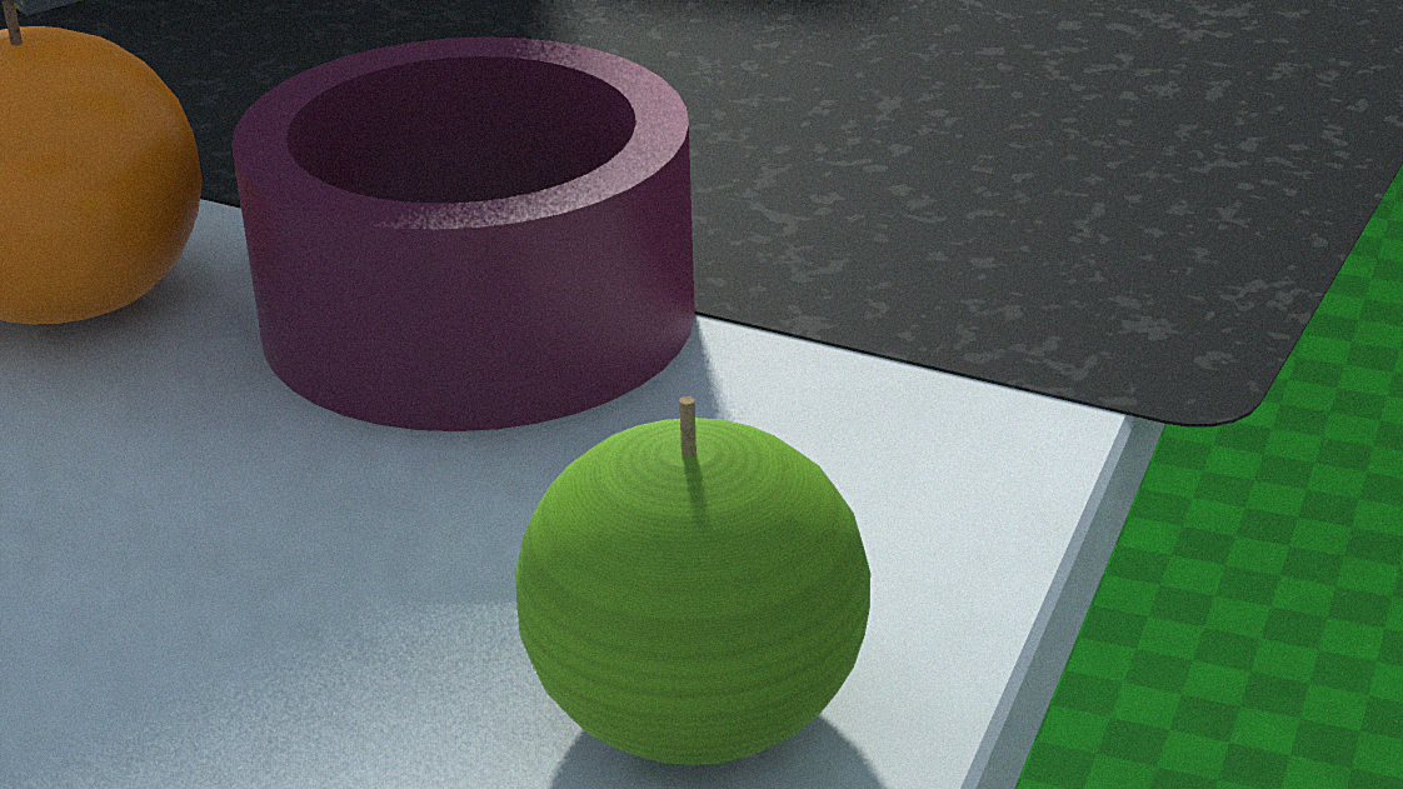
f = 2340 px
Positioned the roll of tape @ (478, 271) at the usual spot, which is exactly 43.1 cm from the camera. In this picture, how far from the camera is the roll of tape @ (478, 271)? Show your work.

Depth = 43.1 cm (as stated)
So the depth is 43.1 cm.
